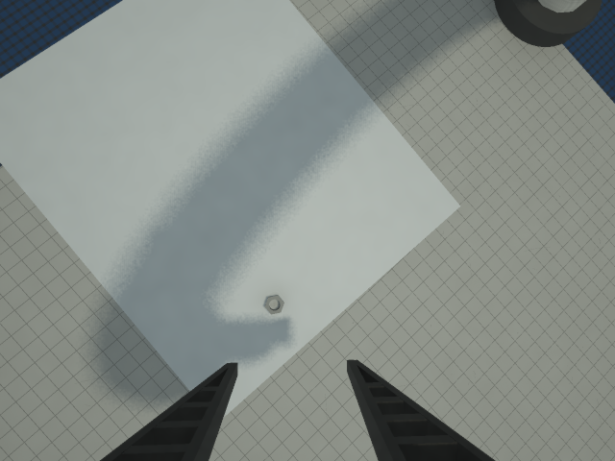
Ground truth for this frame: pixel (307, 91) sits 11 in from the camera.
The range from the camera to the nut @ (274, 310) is 10 in.
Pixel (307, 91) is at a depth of 11 in.
